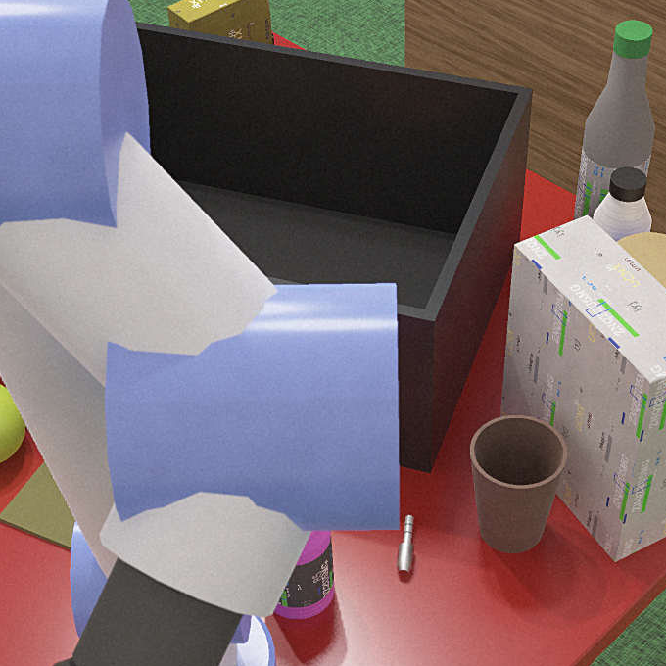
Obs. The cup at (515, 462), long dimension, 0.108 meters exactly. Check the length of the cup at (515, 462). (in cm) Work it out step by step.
Real size = 10.8 cm, as given
No estimate is needed, so the answer is 10.8 cm.
